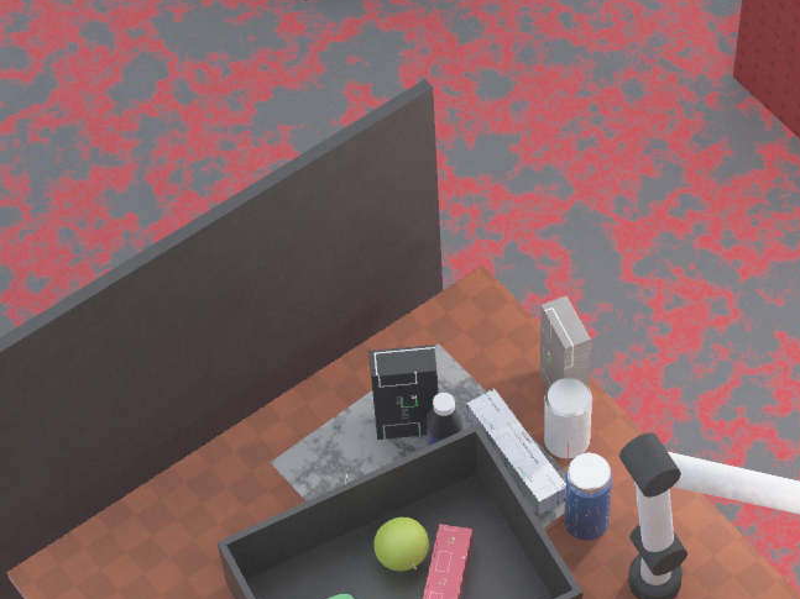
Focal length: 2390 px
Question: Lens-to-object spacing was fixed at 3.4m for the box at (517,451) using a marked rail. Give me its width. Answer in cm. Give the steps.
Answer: Depth ~ 340.0 cm (given)
Opposite edges: (502, 461), (532, 439)
Apparent size = sqrt((532 - 502)**2 + (461 - 439)**2) = 37 px
True size = depth * apparent size / focal length = 340.0 * 37 / 2390 = 5.3 cm
